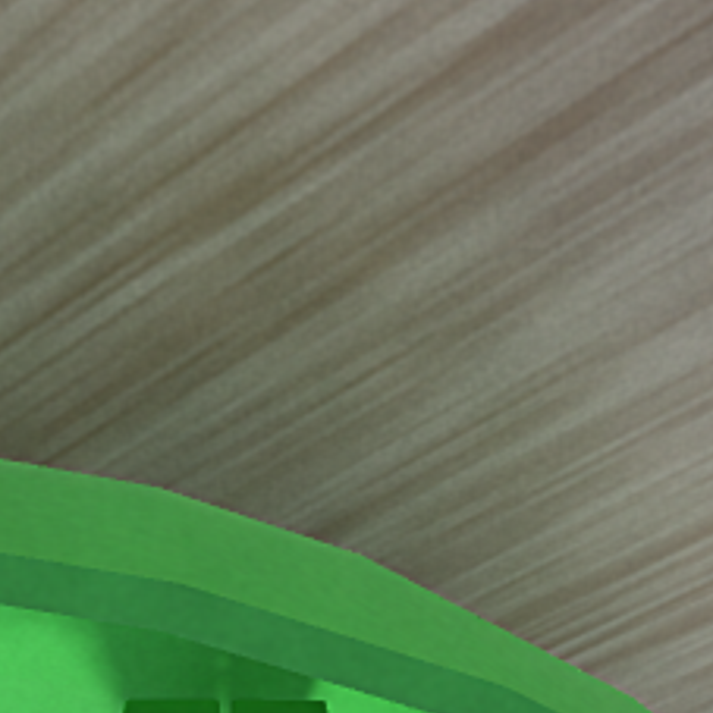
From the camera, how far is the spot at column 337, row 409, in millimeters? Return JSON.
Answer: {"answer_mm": 100}
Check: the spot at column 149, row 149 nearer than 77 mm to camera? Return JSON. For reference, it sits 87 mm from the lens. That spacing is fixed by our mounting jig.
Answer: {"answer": false}
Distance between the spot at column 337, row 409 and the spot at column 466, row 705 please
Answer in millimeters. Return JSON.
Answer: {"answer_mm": 53}
